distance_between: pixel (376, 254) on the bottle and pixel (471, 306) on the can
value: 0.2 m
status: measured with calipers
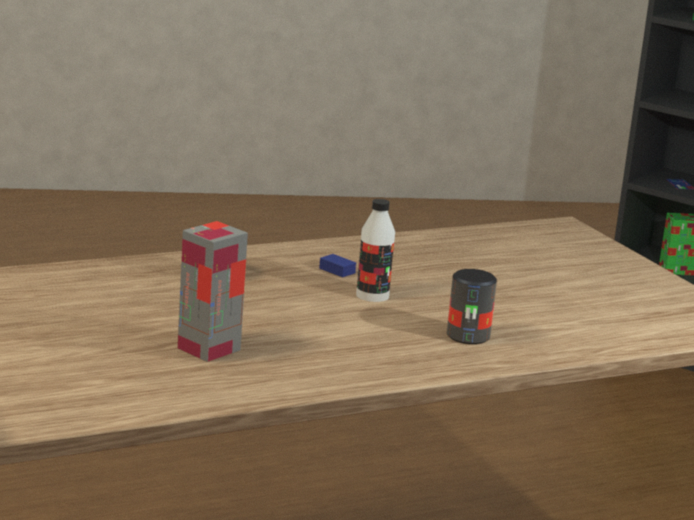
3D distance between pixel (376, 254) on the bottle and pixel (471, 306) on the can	0.2 m
